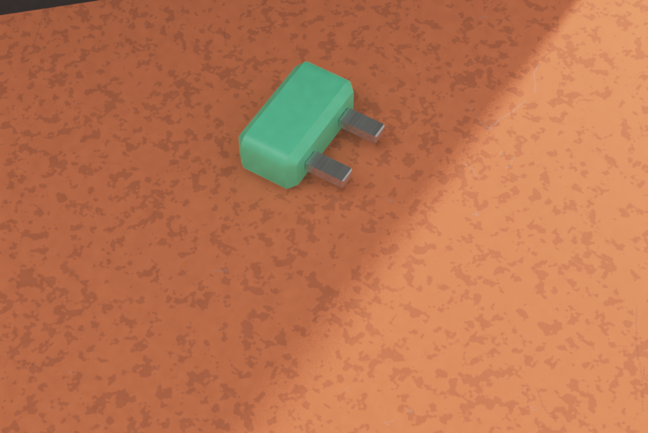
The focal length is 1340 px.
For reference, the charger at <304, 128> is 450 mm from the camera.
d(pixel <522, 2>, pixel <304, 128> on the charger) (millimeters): 113
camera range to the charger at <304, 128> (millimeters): 450
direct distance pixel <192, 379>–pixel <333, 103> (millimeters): 108
